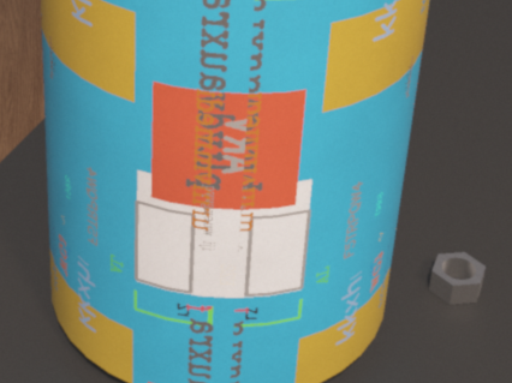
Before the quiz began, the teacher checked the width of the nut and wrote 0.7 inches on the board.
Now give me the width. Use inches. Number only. 0.7
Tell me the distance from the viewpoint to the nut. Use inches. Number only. 18.9
